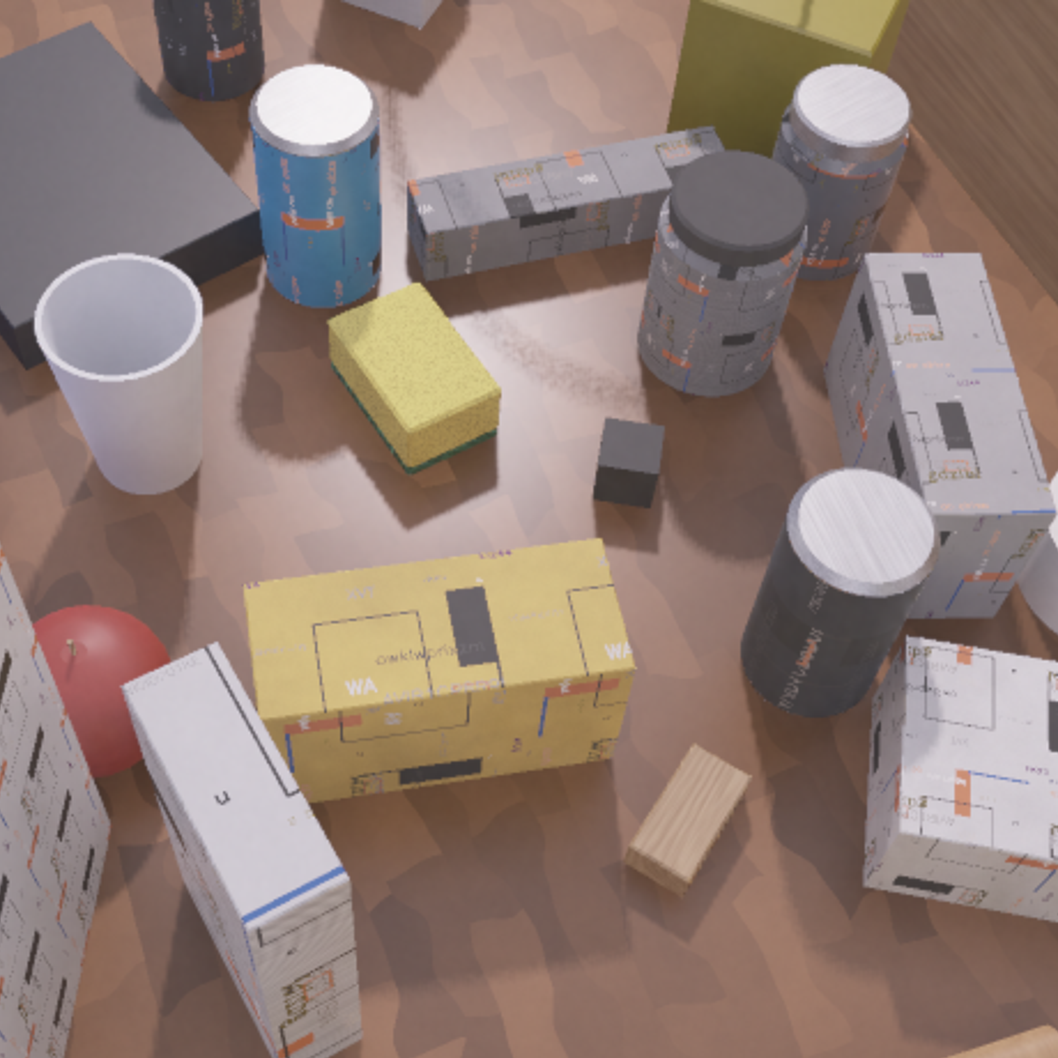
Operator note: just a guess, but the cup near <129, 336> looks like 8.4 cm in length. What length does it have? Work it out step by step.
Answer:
Depth ≈ 78.5 cm
Edge pixels: (118, 256), (118, 486)
Apparent size = 486 - 256 = 230 px
Focal length ≈ 1580 px
Actual size = depth × apparent size / focal length = 78.5 × 230 / 1580 = 11.4 cm
